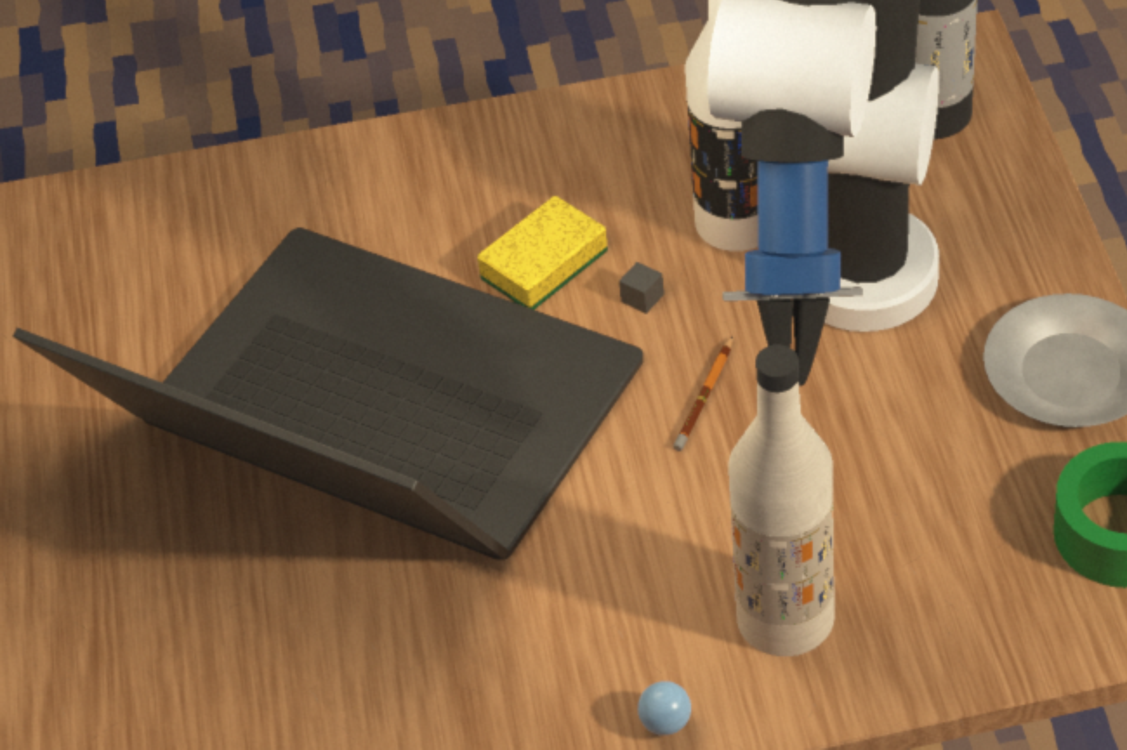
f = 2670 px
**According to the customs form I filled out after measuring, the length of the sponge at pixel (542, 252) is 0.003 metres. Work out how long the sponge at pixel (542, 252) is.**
I think there's been a mix-up: it looks like 0.1 metres, not 0.003 metres.

